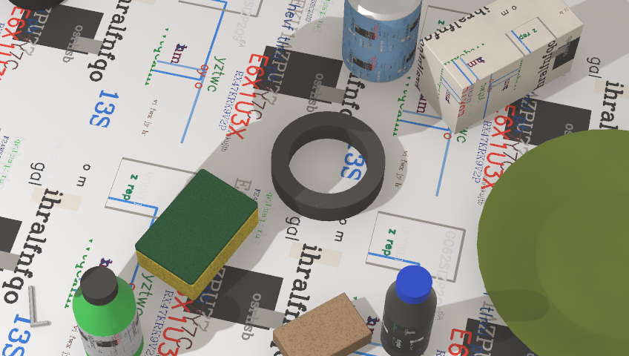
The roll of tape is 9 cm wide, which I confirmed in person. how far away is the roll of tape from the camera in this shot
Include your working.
Real size ≈ 9.0 cm (from the question)
Opposite edges: (271, 166), (384, 166)
Size in the image = 384 - 271 = 113 px
Focal length ≈ 1410 px
Distance from the camera = focal length · real size / size in the image = 1410 · 9.0 / 113 = 112.3 cm
